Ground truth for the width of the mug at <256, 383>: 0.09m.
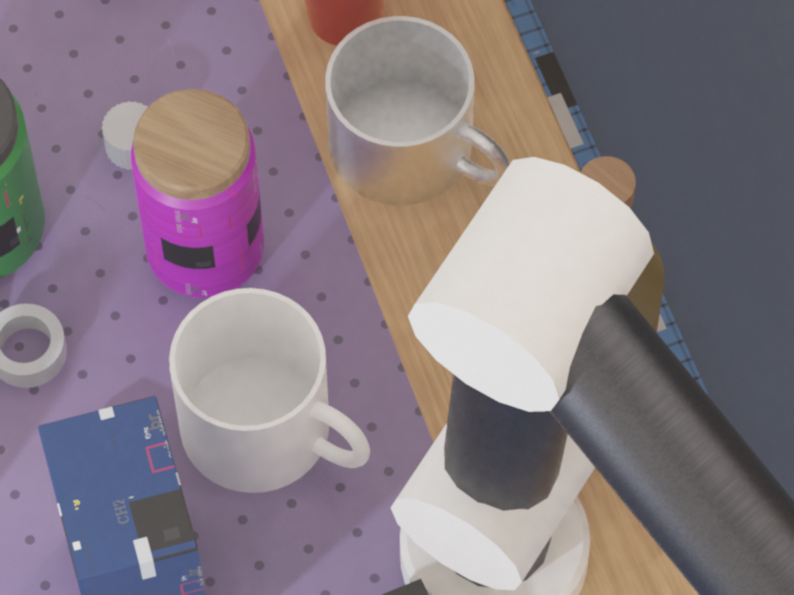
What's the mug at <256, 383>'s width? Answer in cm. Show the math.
True size ≈ 9.0 cm, as given
No estimate is needed, so the answer is 9.0 cm.
